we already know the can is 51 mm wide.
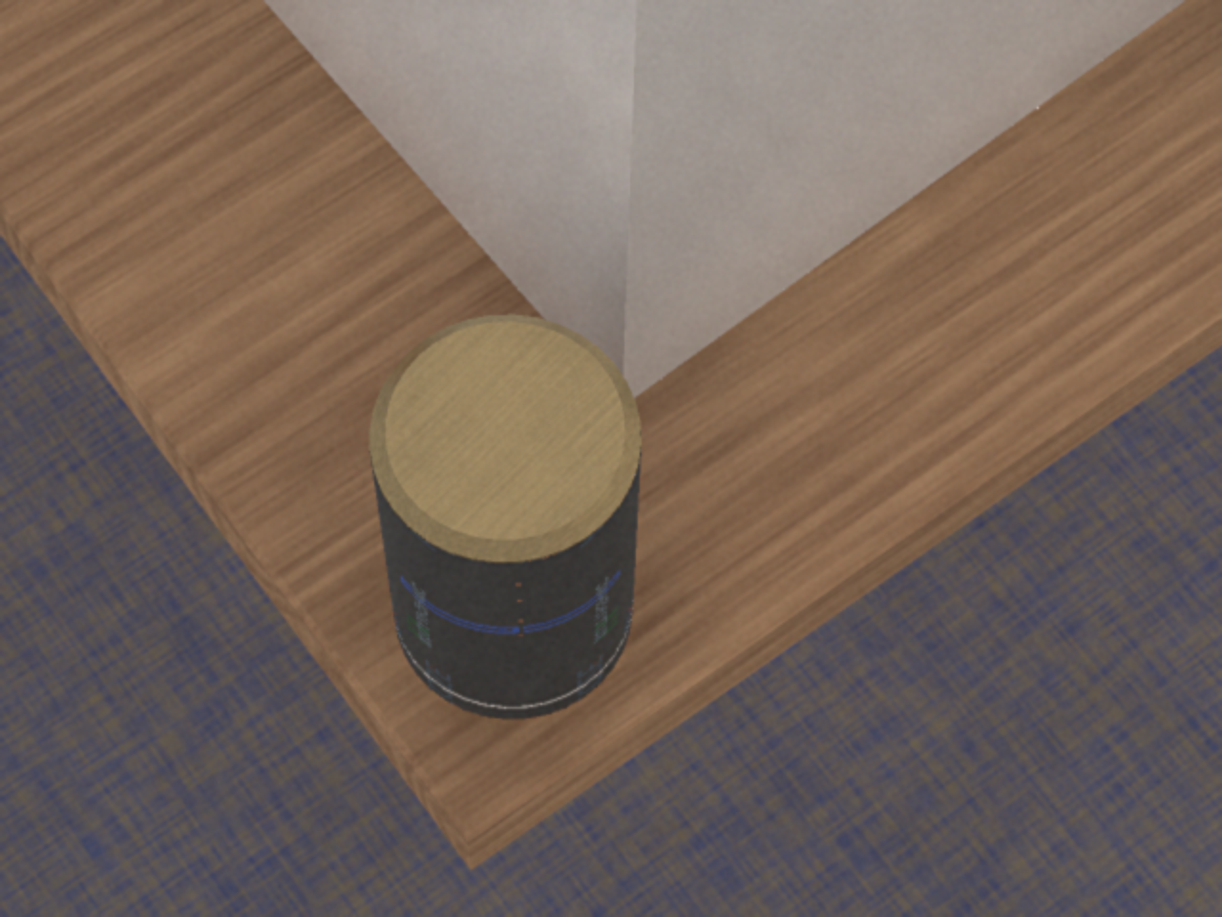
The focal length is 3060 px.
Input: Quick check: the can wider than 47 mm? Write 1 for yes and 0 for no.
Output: 1
